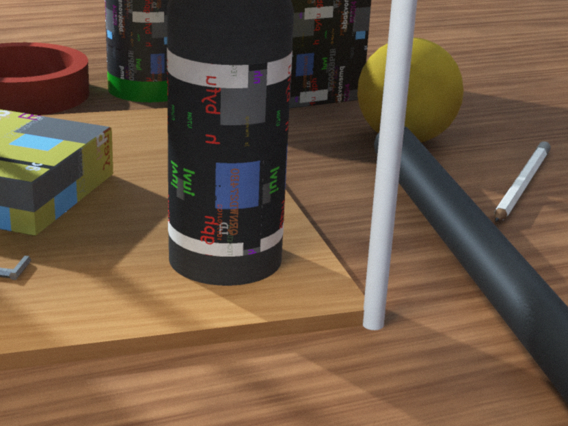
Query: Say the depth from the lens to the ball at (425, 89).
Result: 60.5 centimetres.
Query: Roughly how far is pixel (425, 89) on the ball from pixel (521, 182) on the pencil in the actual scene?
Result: 8.1 centimetres.
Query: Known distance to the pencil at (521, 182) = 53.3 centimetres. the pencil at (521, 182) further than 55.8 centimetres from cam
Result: Nope.
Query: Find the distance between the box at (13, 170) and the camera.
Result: 44.9 centimetres.
